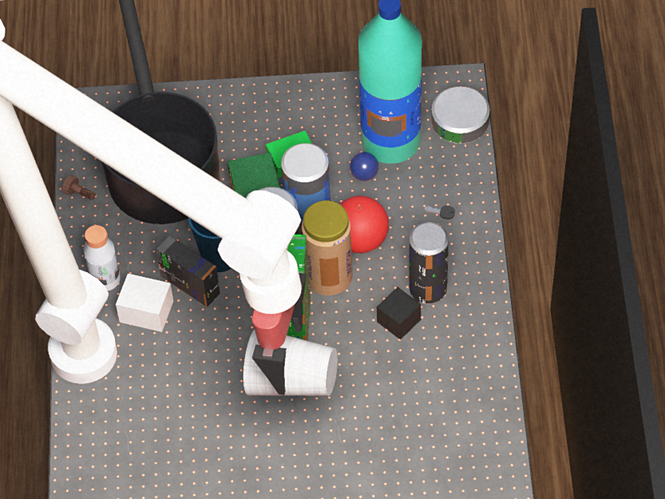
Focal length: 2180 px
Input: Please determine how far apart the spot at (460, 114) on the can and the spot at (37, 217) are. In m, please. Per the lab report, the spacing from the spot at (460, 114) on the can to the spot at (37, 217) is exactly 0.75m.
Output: 0.75m
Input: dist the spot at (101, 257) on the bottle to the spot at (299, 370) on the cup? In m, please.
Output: 0.42m
